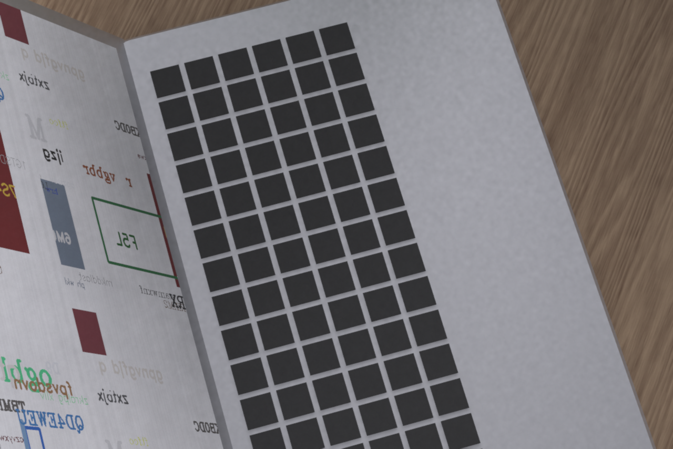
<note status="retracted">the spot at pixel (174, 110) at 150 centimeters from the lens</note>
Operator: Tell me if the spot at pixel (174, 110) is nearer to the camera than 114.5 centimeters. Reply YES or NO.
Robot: YES
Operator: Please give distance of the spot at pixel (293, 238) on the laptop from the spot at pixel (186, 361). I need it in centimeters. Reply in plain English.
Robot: Measured point to point, the spot at pixel (293, 238) on the laptop and the spot at pixel (186, 361) are 9.1 centimeters apart.
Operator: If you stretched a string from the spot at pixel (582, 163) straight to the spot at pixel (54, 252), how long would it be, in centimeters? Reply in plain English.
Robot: The spot at pixel (582, 163) and the spot at pixel (54, 252) are 30 centimeters apart.
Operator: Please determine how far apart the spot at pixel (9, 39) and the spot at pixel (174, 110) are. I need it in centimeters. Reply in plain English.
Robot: The vector from the spot at pixel (9, 39) to the spot at pixel (174, 110) has a length of 11.5 centimeters.
